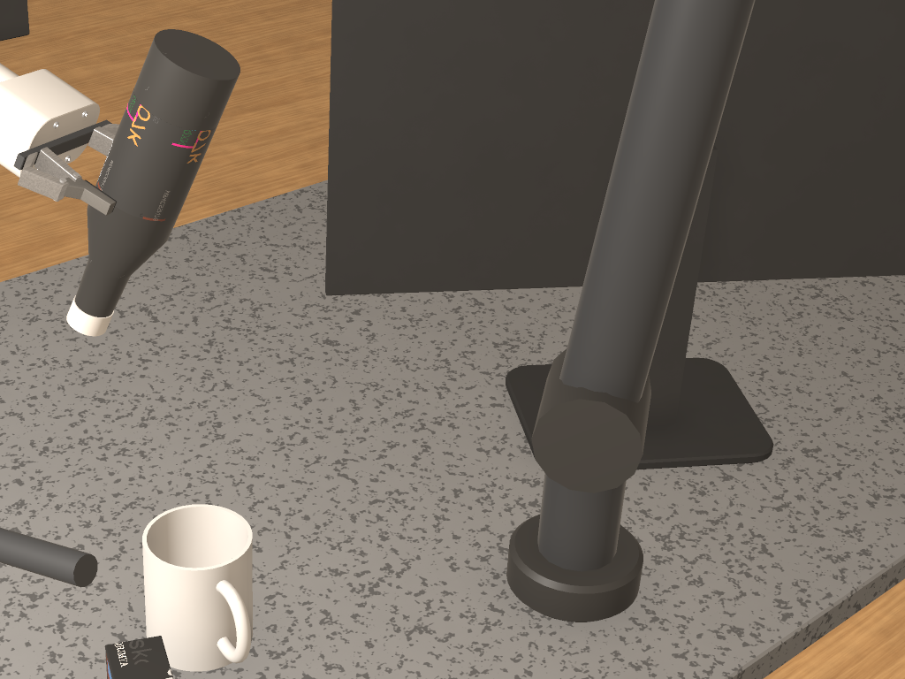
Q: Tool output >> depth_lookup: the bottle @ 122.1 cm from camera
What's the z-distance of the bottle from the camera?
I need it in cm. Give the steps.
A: Distance from the camera: about 122.1 cm (as stated)
So the depth is 122.1 cm.
